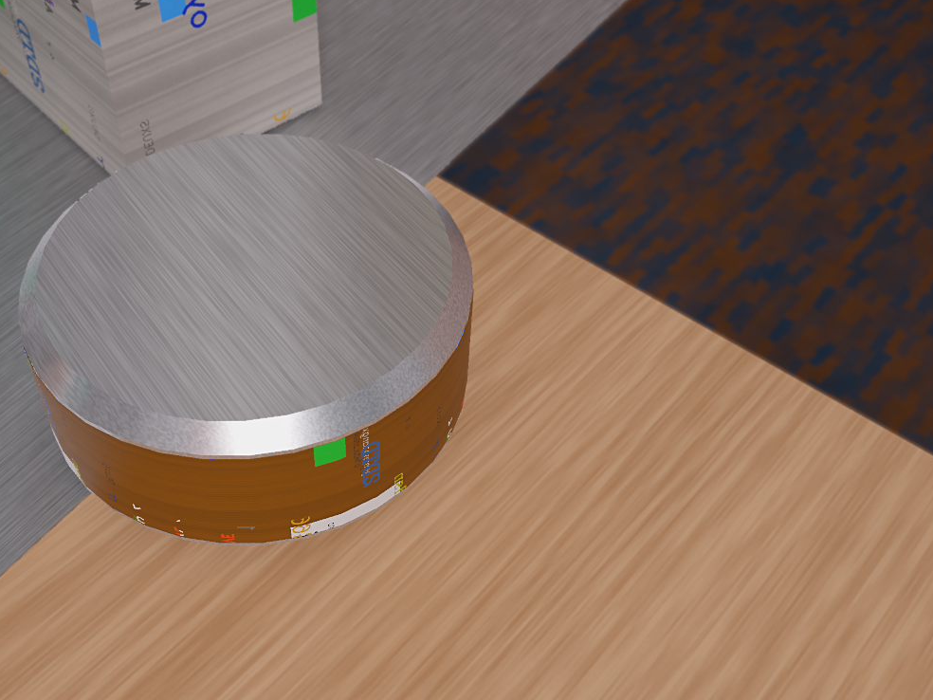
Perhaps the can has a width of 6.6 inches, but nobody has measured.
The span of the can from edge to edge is 3.1 inches.
